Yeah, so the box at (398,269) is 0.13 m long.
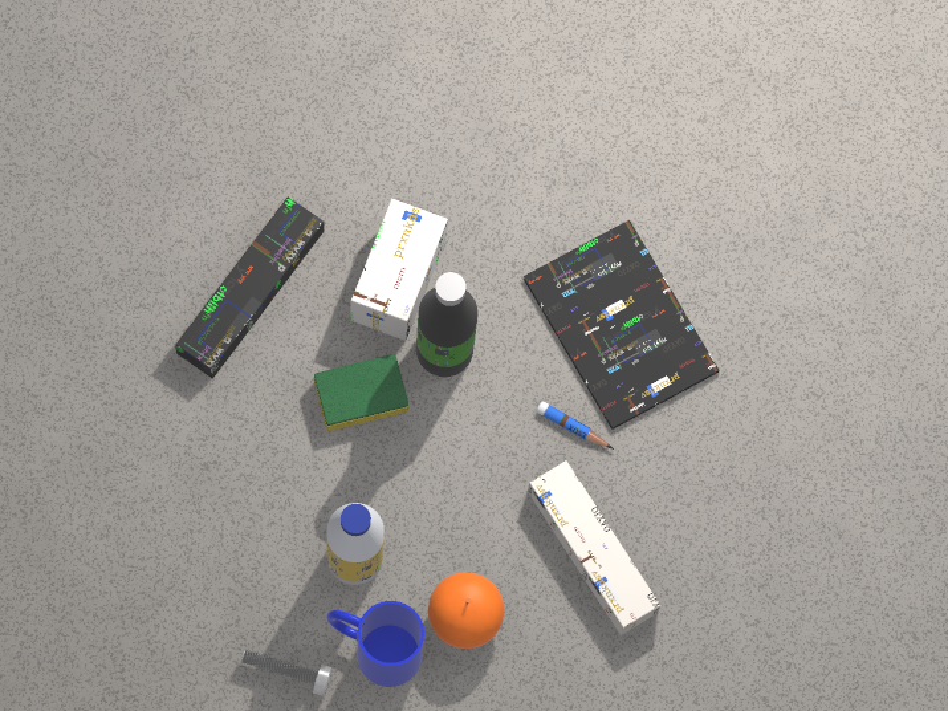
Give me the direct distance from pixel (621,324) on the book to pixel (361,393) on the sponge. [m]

0.28 m

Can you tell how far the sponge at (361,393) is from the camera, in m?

That's 4.03 m.

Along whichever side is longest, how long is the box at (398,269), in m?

0.13 m.

